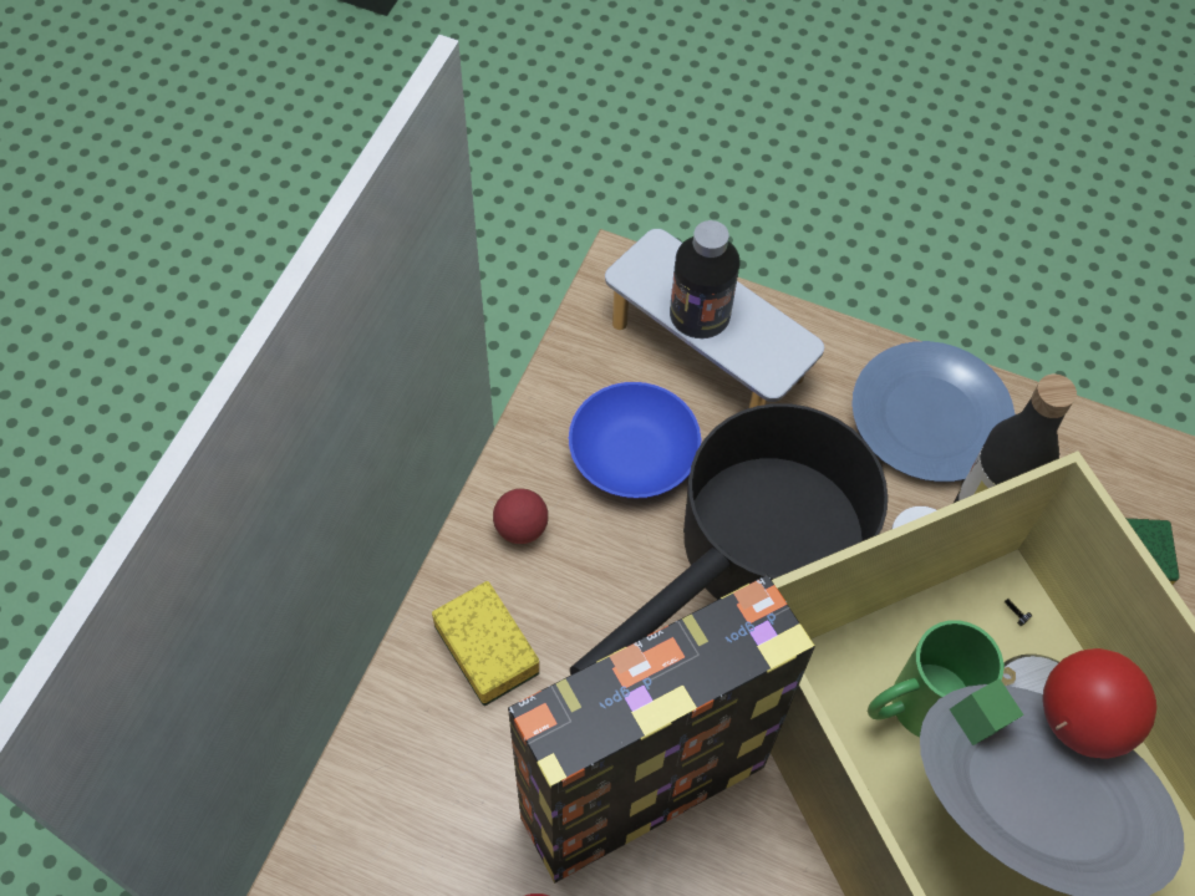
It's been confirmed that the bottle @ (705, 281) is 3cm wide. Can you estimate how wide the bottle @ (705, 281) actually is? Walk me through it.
Real size = 3.0 cm (your figure)
So the width is 3.0 cm.
